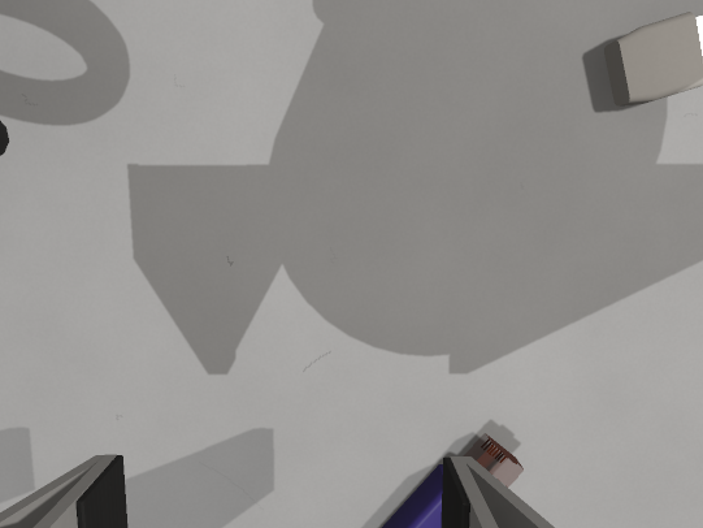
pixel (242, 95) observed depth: 13 cm.
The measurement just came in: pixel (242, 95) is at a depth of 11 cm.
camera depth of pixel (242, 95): 11 cm.
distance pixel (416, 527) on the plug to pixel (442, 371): 4 cm.
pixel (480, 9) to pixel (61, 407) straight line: 13 cm.
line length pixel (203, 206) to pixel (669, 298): 11 cm.
